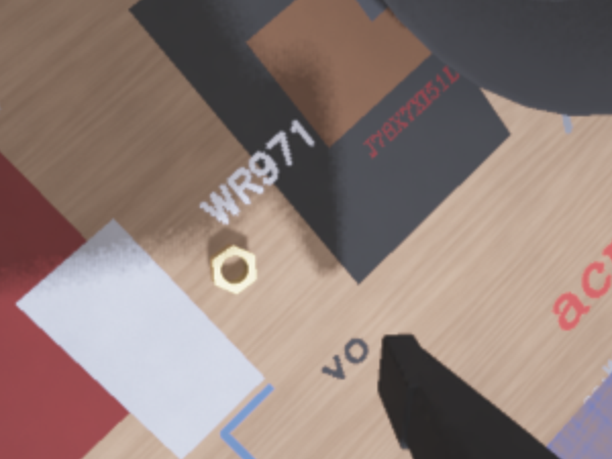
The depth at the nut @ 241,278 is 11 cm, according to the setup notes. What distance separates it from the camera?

11 cm

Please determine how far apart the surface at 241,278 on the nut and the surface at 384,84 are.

roughly 5.7 cm

